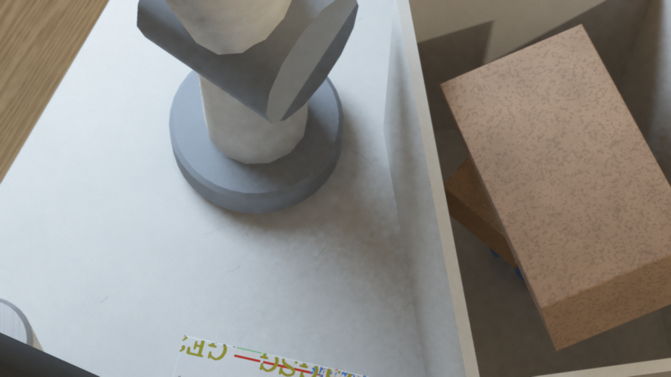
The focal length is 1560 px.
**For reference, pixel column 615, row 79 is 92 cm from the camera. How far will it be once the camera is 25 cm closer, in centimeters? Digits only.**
67

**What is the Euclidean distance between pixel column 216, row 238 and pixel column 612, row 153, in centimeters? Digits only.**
26.9

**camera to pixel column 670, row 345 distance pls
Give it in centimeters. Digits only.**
89.1

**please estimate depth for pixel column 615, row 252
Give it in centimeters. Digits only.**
72.3

